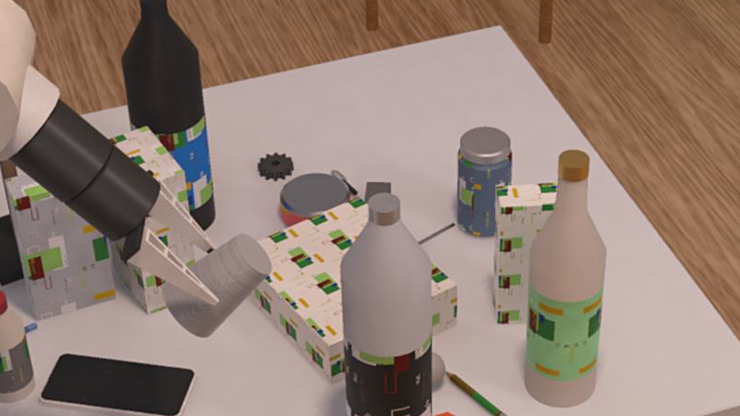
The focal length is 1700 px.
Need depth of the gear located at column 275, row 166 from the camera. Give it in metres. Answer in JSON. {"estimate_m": 2.13}
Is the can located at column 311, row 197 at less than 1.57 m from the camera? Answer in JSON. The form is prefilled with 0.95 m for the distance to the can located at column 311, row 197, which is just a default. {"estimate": false}
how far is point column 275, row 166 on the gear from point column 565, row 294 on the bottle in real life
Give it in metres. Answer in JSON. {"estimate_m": 0.55}
